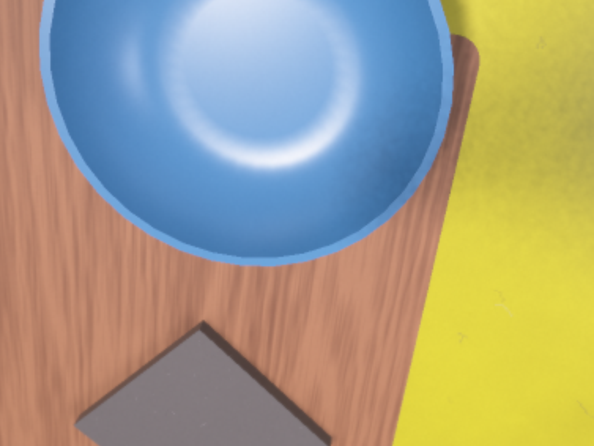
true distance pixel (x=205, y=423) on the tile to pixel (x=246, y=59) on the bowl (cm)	14.8
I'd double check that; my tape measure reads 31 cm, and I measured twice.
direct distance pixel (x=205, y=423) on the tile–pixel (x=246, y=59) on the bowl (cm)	31
